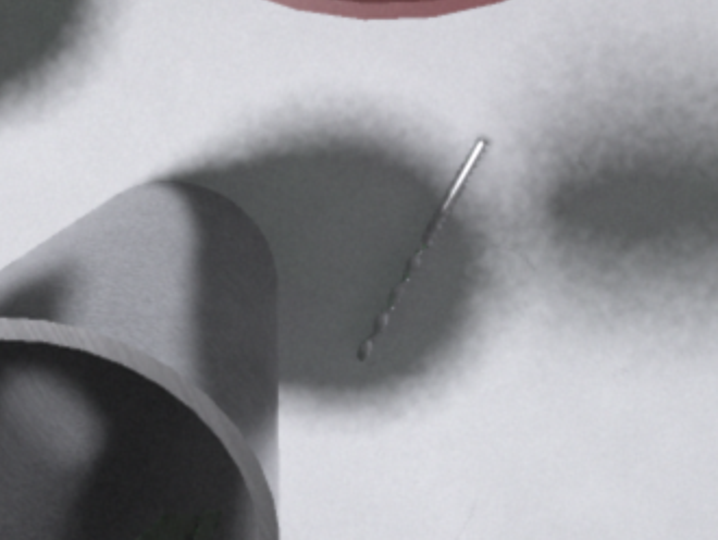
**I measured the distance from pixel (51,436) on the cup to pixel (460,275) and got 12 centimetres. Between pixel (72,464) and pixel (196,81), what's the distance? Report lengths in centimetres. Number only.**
10.5

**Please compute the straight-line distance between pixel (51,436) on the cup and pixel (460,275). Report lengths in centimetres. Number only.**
12

